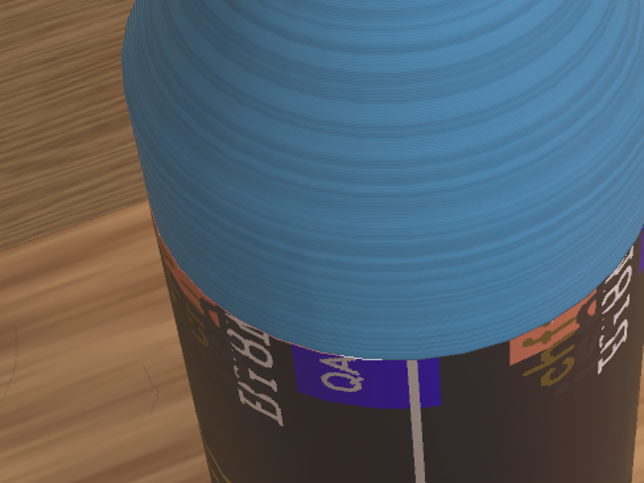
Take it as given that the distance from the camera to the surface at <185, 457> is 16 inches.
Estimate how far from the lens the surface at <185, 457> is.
16 inches
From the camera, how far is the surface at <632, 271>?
10.7 inches
